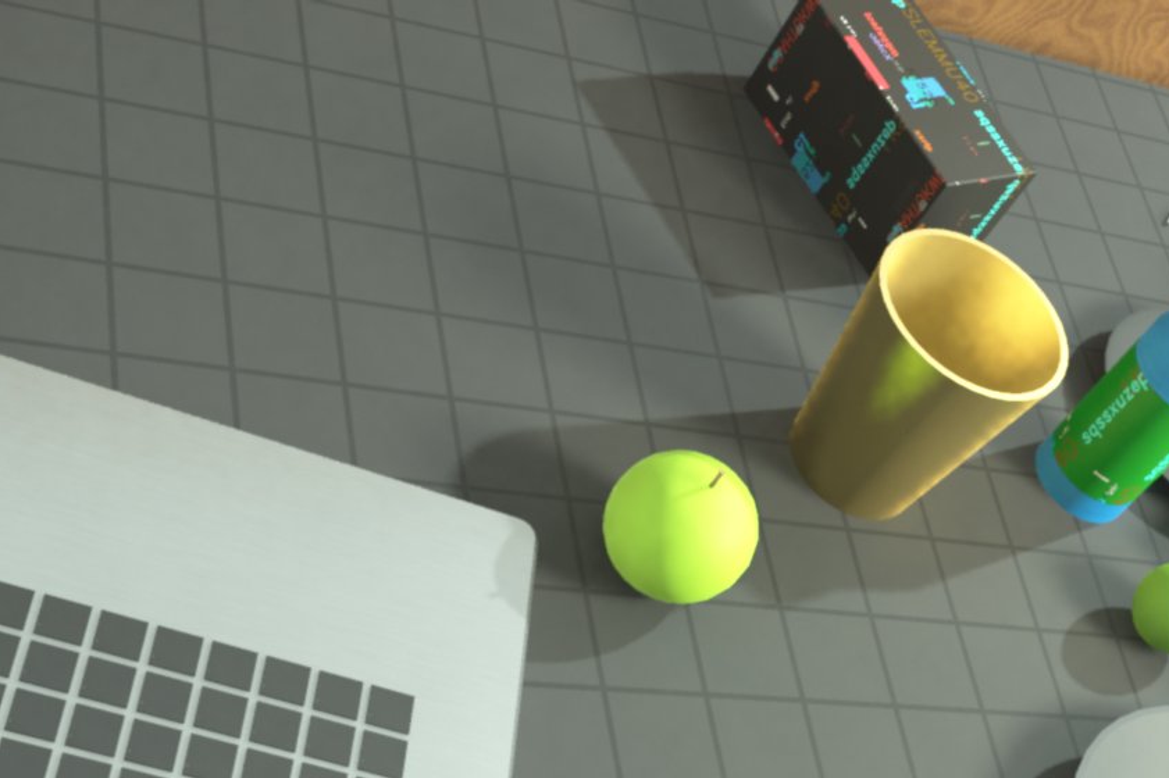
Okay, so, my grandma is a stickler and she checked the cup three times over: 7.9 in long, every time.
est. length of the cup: 7.9 in.
